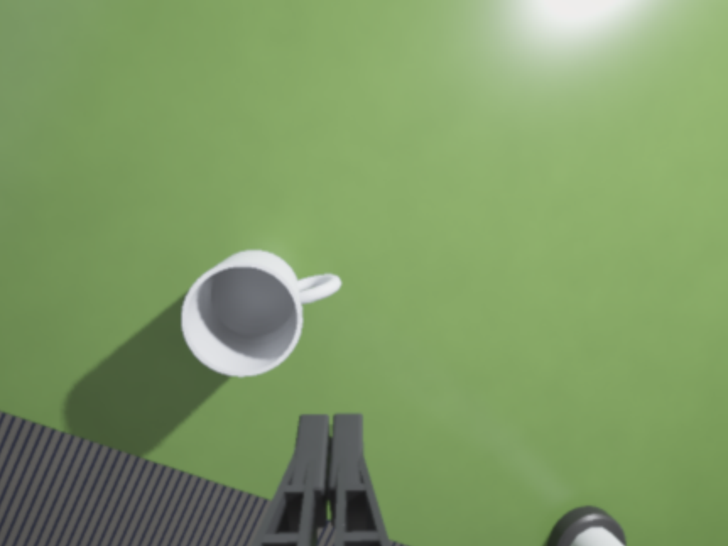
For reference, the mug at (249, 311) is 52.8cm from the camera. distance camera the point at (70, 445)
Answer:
138.7cm
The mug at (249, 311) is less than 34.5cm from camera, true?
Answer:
No
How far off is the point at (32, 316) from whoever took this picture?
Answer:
49.9cm
